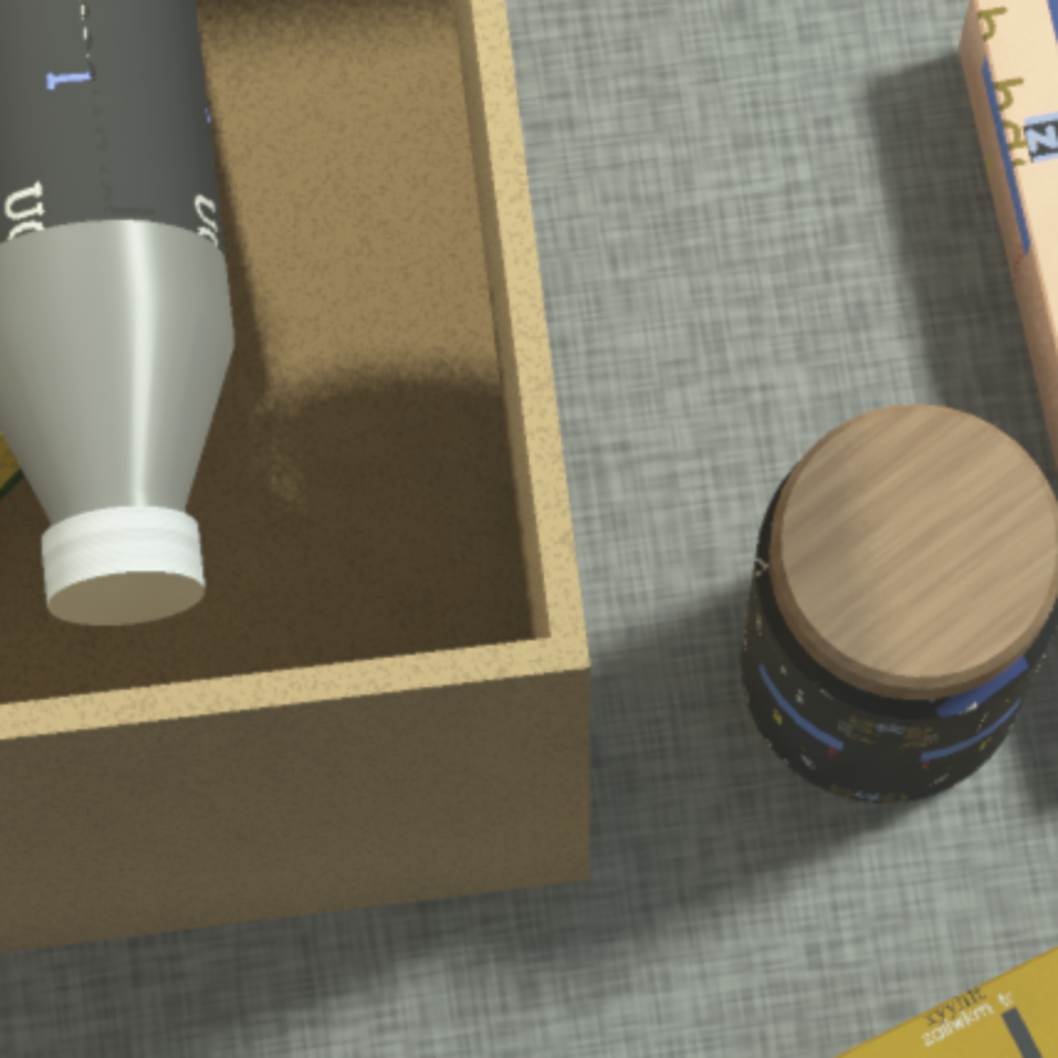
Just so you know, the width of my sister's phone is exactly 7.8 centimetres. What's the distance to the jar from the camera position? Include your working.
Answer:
True size ≈ 6.4 cm
Edge pixels: (751, 578), (1053, 629)
Size in pixels = √((1053 - 751)² + (629 - 578)²) = 306 px
Focal length ≈ 4310 px
Distance from the camera = focal length × true size / size in pixels = 4310 × 6.4 / 306 = 90.1 cm
